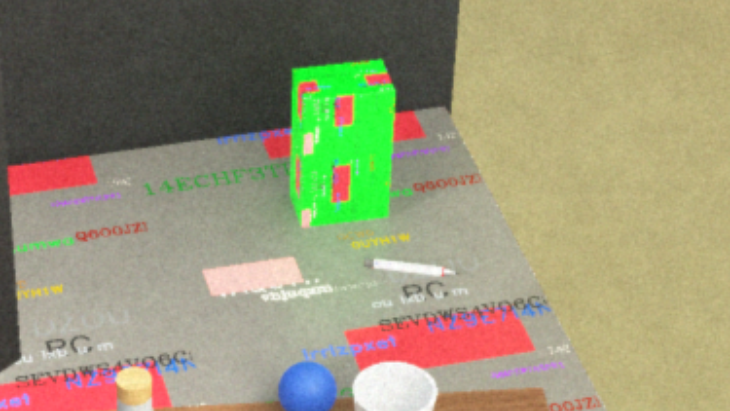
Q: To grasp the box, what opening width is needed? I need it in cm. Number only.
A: 10
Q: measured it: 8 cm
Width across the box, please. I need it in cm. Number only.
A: 8
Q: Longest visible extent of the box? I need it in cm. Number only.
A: 13
